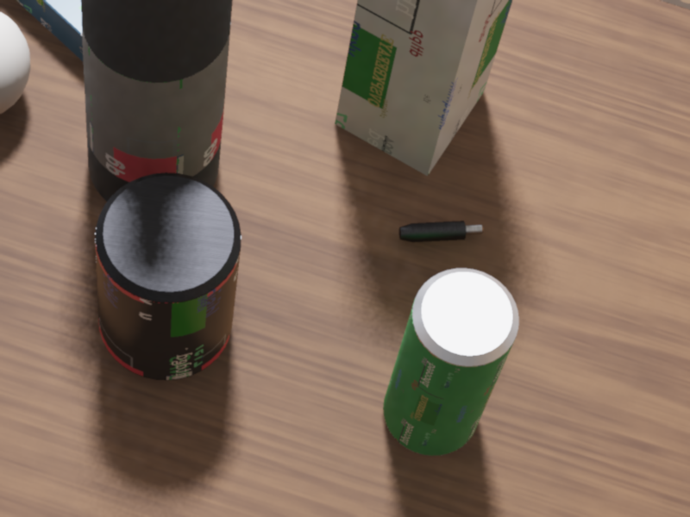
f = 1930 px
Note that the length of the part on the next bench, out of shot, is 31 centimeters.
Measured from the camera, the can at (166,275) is 97 centimeters away.
